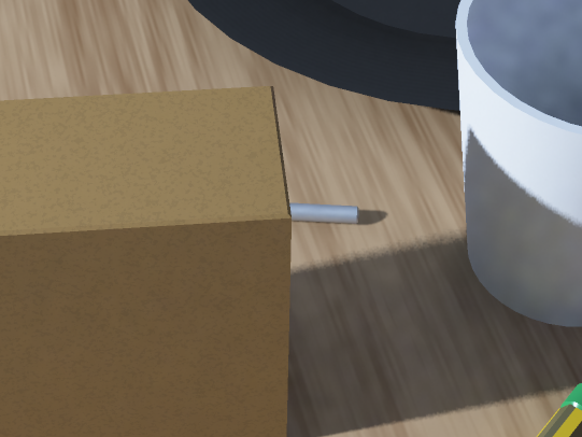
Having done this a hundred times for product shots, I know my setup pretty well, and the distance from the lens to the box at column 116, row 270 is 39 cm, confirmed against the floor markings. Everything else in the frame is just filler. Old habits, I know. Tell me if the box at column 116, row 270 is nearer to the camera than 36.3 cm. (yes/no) No.
